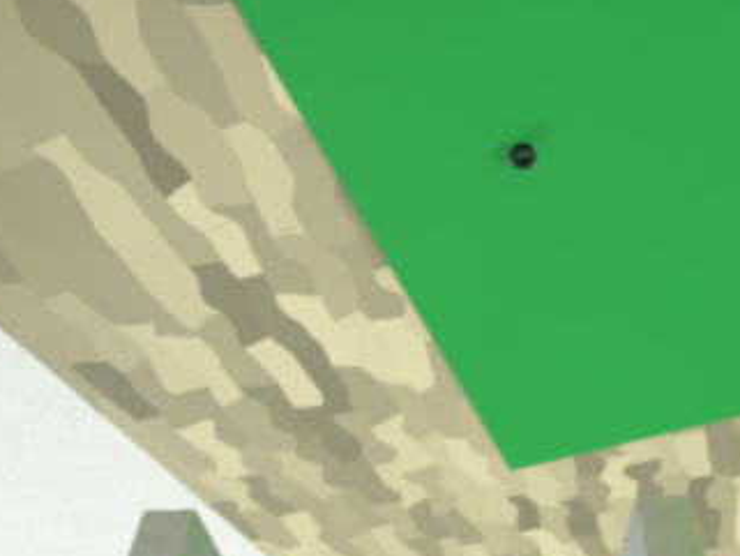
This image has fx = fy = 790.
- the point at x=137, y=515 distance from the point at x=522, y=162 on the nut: 1732 millimetres.
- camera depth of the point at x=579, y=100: 309 millimetres.
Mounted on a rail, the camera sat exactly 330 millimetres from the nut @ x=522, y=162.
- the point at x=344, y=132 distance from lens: 328 millimetres.
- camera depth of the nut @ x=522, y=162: 330 millimetres.
